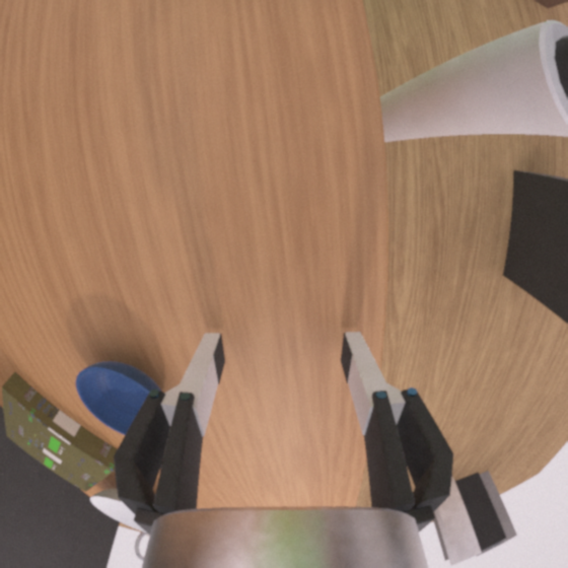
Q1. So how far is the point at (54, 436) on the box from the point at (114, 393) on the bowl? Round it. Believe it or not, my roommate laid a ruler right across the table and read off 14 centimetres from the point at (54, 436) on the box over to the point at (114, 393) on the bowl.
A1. You said it's 14 centimetres.

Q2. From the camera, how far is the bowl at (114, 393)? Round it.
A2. The camera is 20 centimetres from the bowl at (114, 393).

